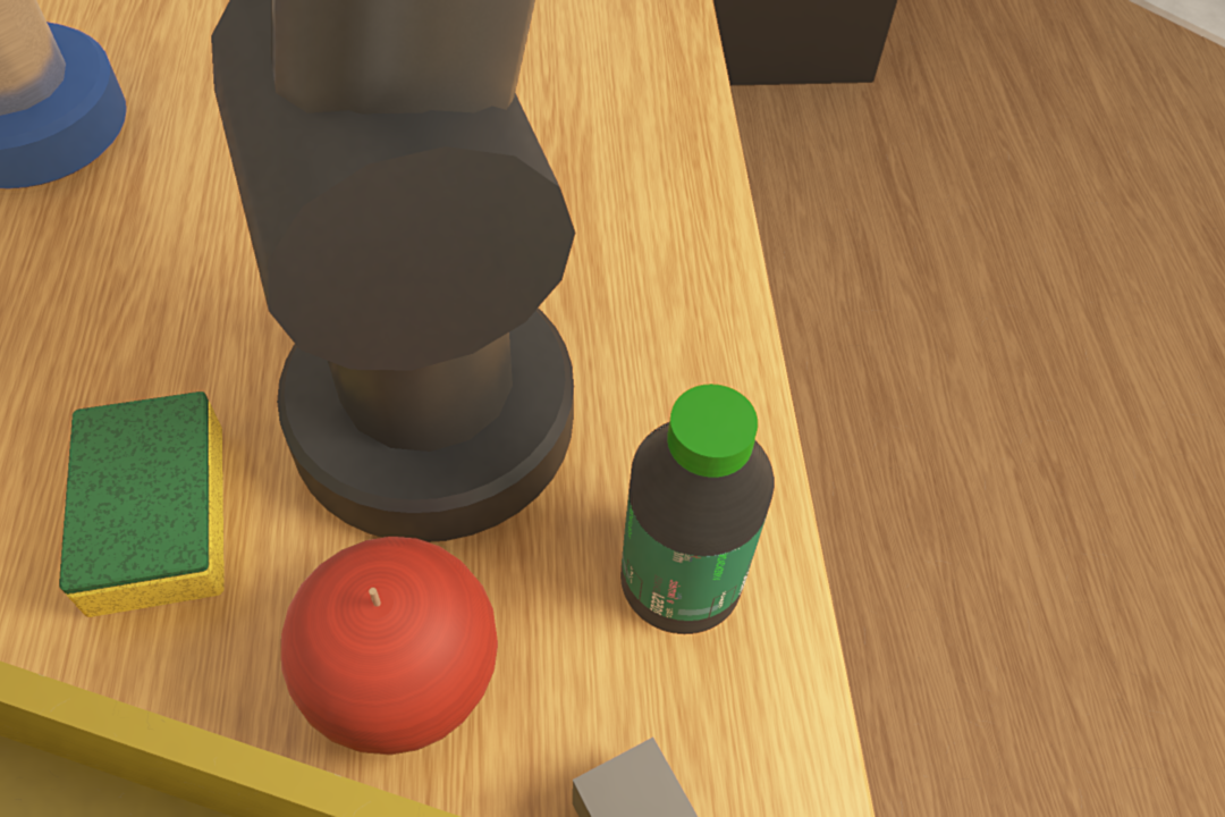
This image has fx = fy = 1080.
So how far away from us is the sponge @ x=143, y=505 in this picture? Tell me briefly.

Roughly 45 cm from the viewpoint.

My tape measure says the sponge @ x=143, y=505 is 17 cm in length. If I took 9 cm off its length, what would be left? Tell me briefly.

It works out to 8 cm.

